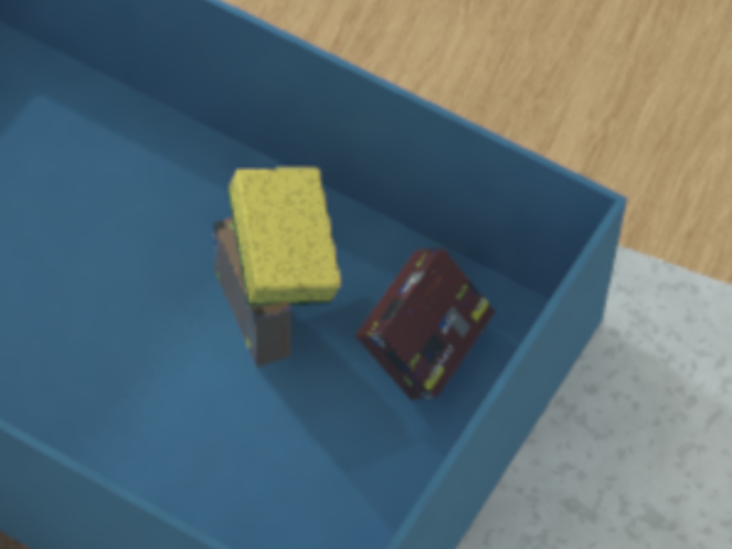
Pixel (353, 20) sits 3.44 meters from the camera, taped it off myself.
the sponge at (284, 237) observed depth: 2.14 meters
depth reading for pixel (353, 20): 3.44 meters
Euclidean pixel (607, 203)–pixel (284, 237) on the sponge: 0.27 meters
